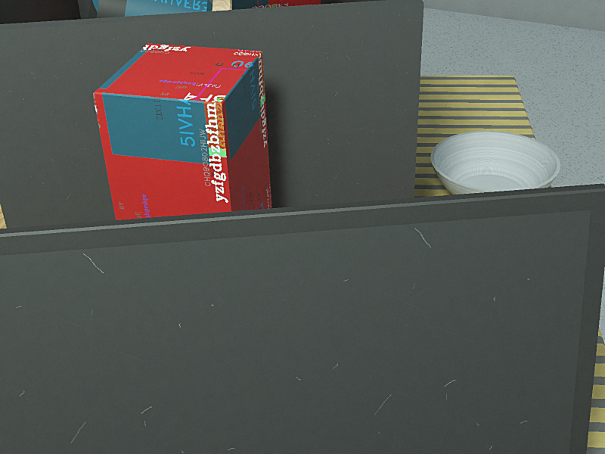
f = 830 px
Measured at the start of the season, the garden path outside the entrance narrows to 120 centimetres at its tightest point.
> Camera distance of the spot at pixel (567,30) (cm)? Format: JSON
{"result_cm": 357}
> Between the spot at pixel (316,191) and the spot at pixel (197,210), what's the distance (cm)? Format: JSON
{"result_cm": 15}
